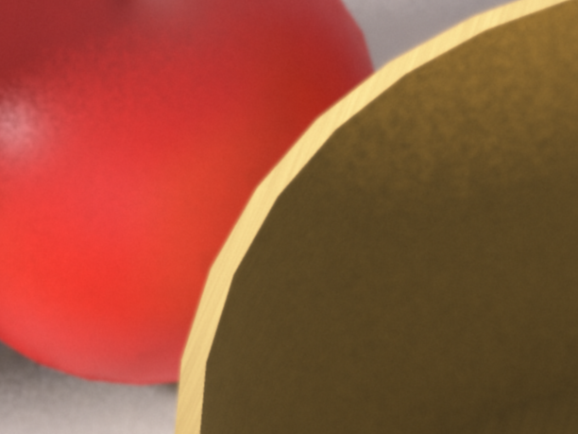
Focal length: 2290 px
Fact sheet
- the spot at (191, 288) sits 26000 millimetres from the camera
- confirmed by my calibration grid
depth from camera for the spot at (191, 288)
I think there's been a mix-up: it looks like 350 millimetres, not 26000 millimetres.
